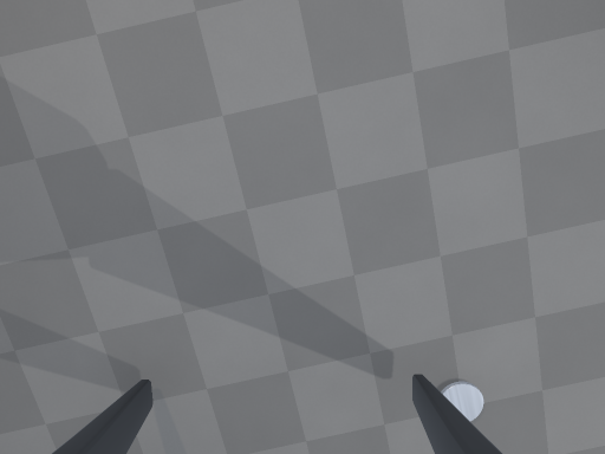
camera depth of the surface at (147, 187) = 132mm
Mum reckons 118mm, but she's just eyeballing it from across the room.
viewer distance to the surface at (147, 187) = 132mm
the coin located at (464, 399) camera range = 151mm
